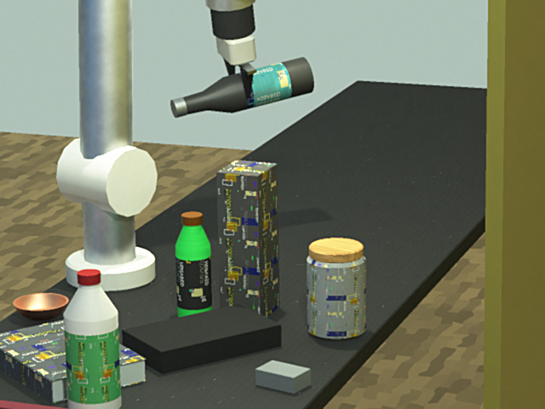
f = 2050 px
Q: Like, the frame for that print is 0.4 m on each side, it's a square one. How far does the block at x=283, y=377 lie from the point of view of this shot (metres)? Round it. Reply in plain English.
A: I'd estimate 2.7 m.
